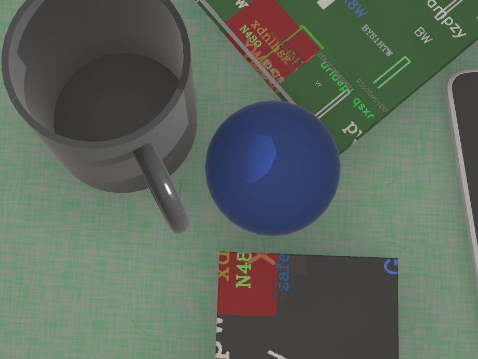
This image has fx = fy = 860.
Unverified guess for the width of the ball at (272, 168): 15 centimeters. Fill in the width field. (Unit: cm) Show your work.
Distance from the camera ≈ 41.2 cm
Endpoints: (215, 204), (329, 131)
Apparent size = √((329 - 215)² + (204 - 131)²) = 135 px
Real size = distance from the camera · apparent size / focal length = 41.2 · 135 / 860 = 6.5 cm
